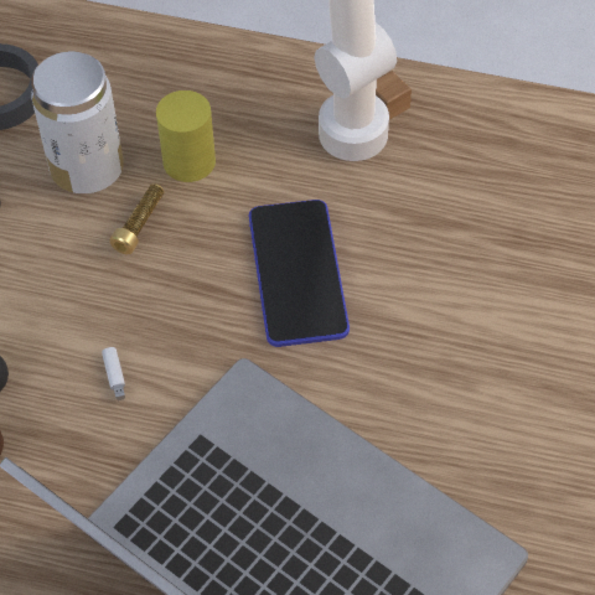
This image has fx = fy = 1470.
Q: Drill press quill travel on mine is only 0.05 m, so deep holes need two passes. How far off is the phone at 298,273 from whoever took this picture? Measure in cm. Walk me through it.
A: Actual span ≈ 7.4 cm
Opposite edges: (258, 278), (337, 267)
Apparent span = √((337 - 258)² + (278 - 267)²) = 80 px
Depth = focal length × actual span / apparent span = 1470 × 7.4 / 80 = 136.0 cm
